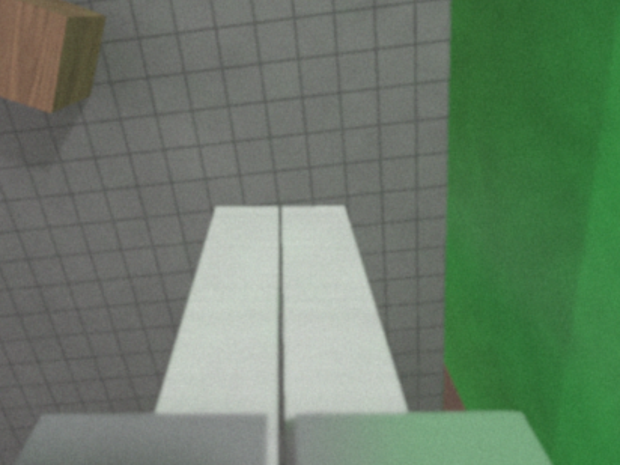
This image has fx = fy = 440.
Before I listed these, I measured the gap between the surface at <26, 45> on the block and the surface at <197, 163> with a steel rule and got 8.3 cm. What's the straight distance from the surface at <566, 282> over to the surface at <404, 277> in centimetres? I get 17.9 cm.
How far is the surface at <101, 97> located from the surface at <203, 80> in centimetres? It comes to 4.7 cm.
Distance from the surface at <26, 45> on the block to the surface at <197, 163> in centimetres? It's 8.3 cm.
